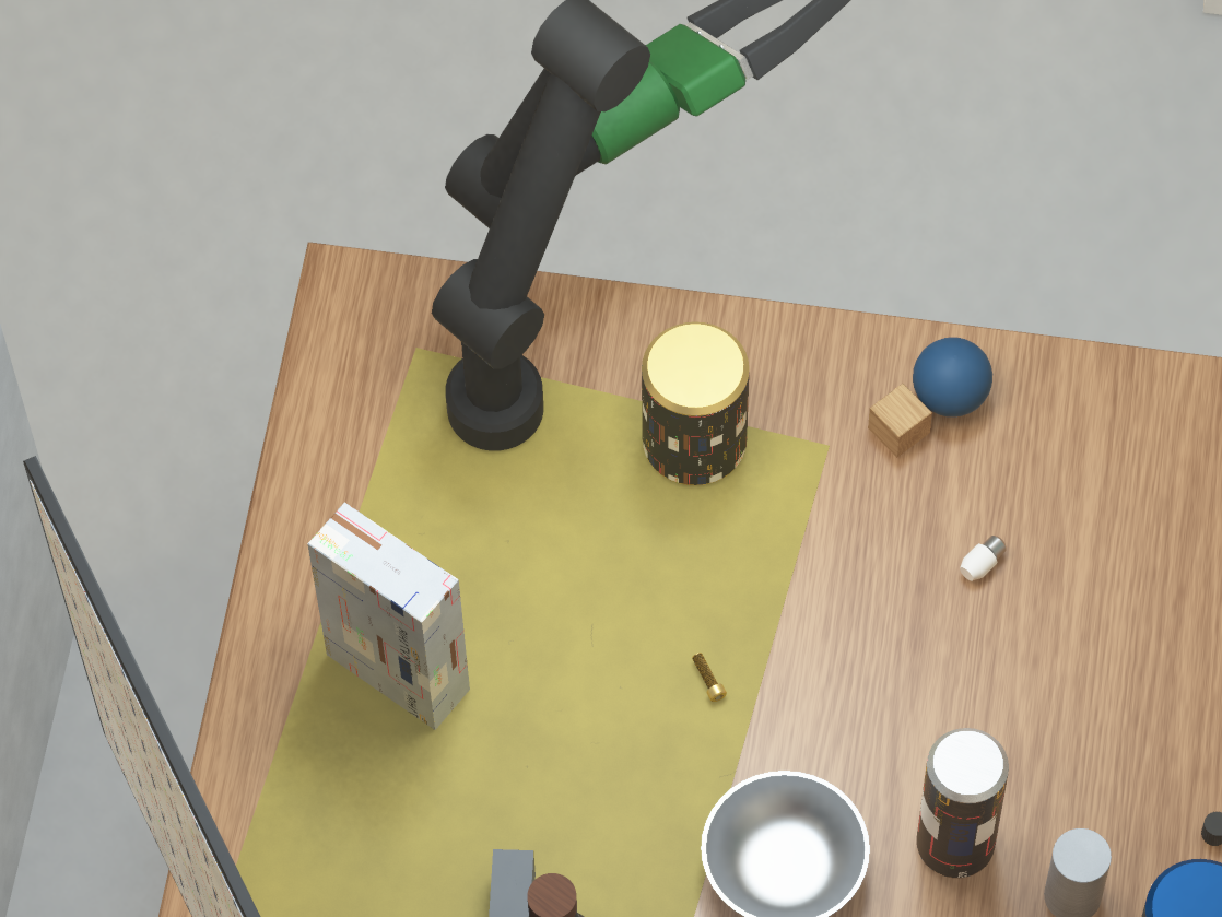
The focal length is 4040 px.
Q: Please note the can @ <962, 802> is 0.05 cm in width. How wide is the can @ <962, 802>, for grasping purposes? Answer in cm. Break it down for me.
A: 0.05 cm can't be right, so I'll go by the picture.
Distance ≈ 261.9 cm
Edge pixels: (921, 797), (1001, 808)
Size in pixels = sqrt((1001 - 921)^2 + (808 - 797)^2) = 81 px
Real size = distance * size in pixels / focal length = 261.9 * 81 / 4040 = 5.3 cm
